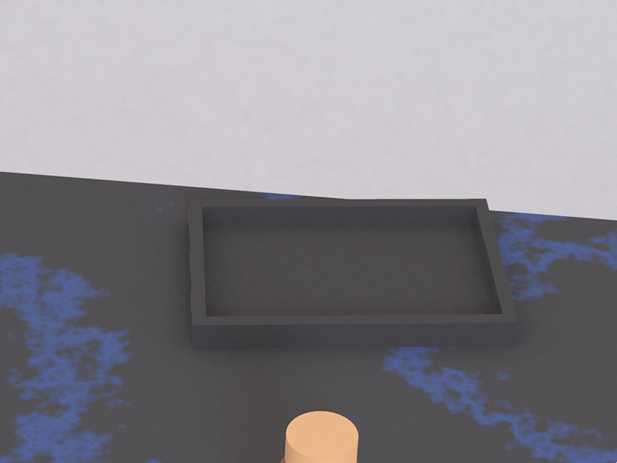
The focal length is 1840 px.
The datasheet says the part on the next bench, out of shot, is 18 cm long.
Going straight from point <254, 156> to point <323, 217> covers 181 cm.
